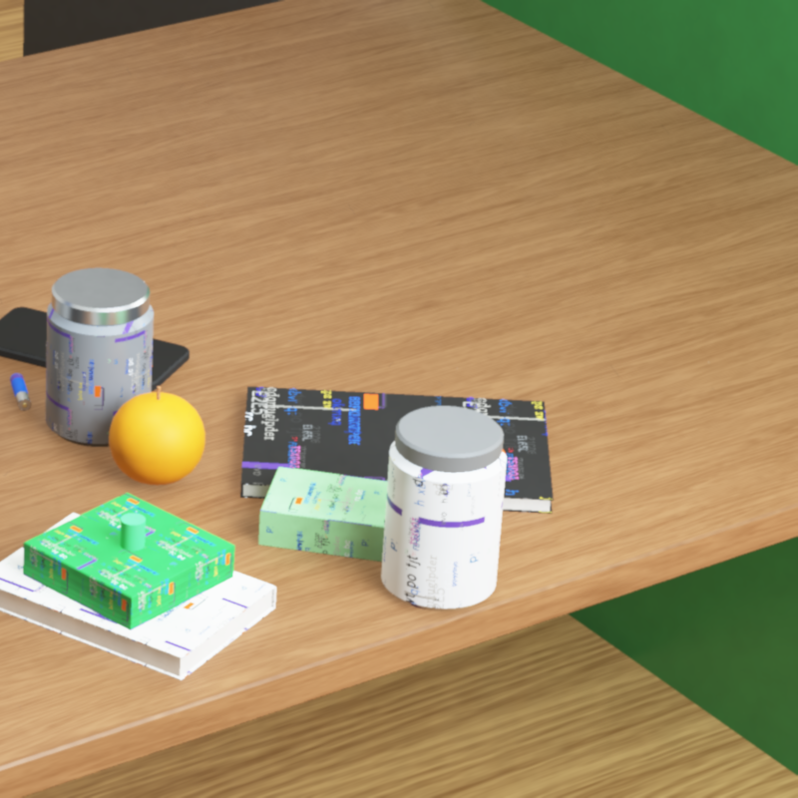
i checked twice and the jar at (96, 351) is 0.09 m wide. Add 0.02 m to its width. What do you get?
0.11 m.

